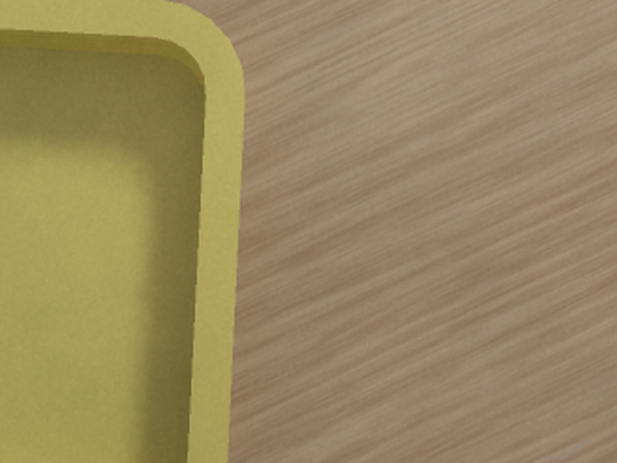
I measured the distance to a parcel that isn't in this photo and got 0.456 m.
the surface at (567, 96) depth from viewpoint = 0.174 m
